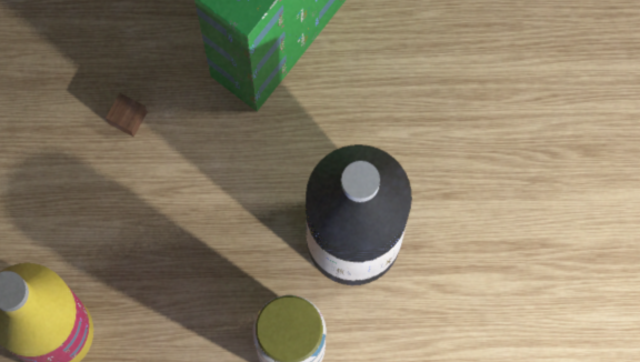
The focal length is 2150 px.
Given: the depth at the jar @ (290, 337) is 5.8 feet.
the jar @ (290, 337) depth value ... 5.8 feet
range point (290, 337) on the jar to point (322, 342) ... 0.1 feet
